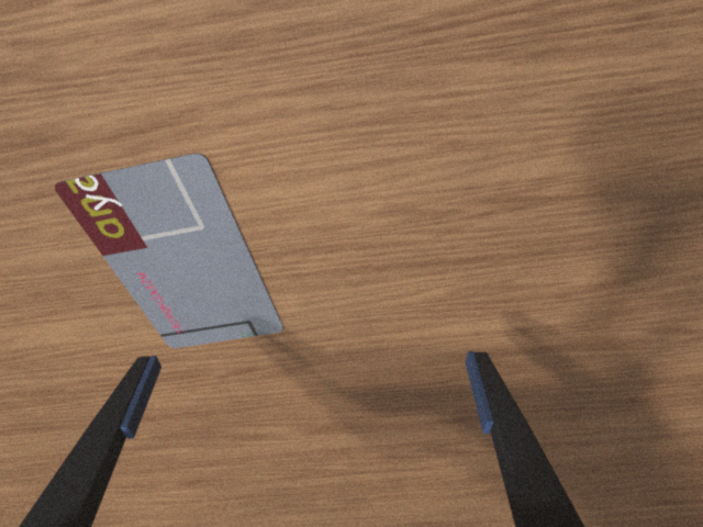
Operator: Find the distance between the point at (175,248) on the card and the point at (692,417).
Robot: Approximately 11 in.
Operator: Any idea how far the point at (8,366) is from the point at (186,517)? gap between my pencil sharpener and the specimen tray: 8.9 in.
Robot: Approximately 7 in.
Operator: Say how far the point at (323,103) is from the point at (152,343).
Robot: Approximately 5 in.
